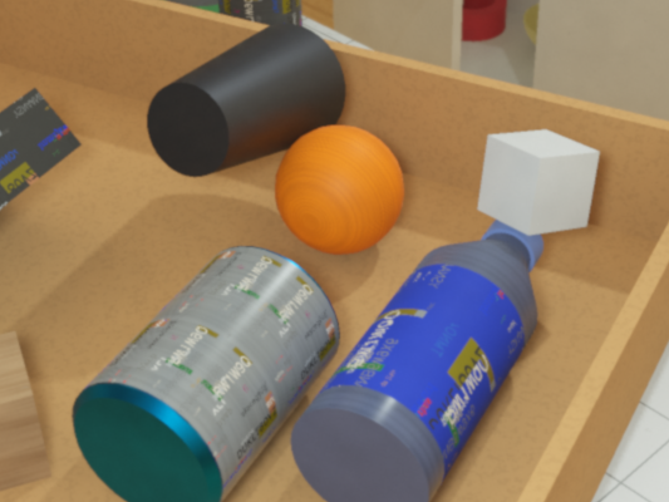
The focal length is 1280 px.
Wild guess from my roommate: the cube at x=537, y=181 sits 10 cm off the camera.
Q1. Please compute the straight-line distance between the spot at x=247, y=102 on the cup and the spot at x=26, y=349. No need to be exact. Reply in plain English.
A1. 16 cm

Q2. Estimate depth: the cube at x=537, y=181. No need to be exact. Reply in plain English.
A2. 61 cm.

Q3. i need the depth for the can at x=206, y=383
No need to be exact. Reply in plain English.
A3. About 52 cm from the camera.

